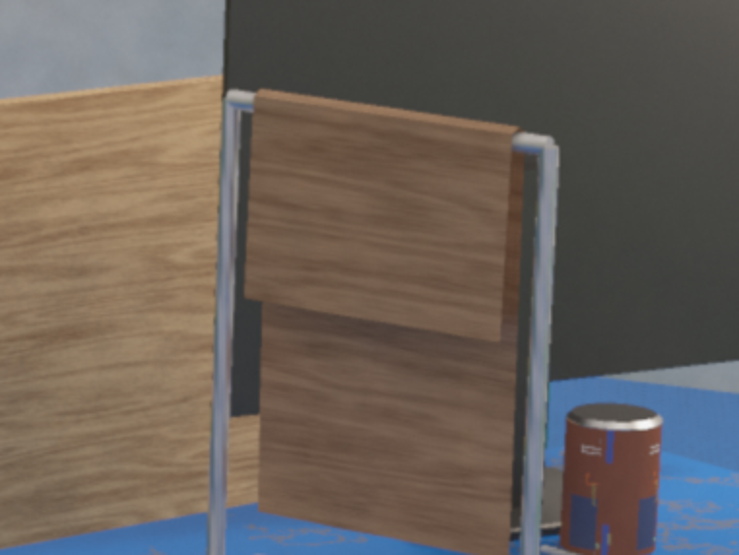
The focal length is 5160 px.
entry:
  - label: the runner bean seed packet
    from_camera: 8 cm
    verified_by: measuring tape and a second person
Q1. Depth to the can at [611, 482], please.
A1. 392 cm

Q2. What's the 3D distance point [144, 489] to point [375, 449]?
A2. 72 cm

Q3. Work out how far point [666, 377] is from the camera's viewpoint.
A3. 769 cm

